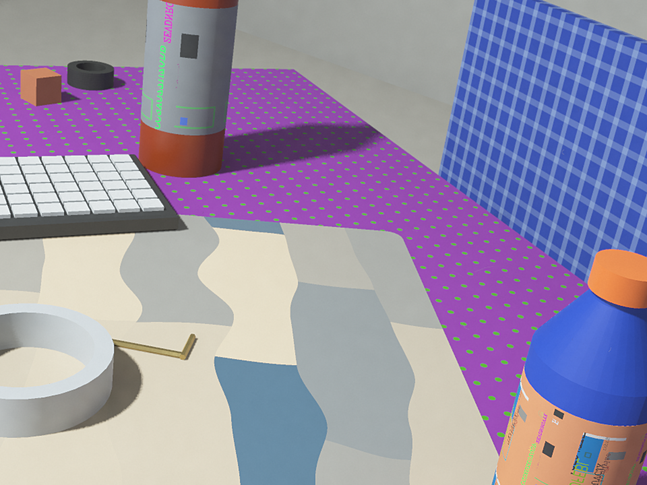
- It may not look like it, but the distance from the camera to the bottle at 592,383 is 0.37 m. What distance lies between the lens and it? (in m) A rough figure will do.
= 0.37
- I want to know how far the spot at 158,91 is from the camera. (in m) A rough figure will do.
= 0.74
